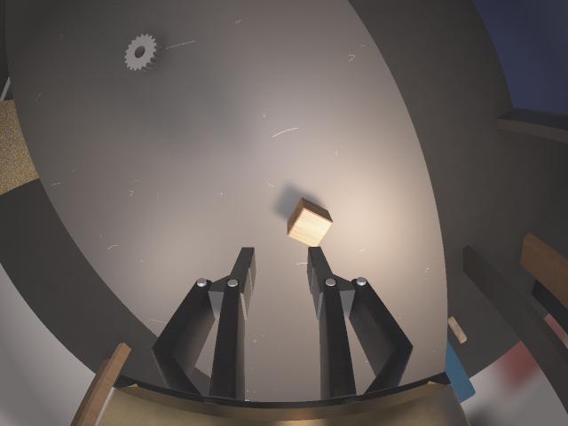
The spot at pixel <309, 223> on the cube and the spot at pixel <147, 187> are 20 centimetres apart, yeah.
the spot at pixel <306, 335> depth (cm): 34
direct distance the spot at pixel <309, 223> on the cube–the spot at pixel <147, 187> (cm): 20
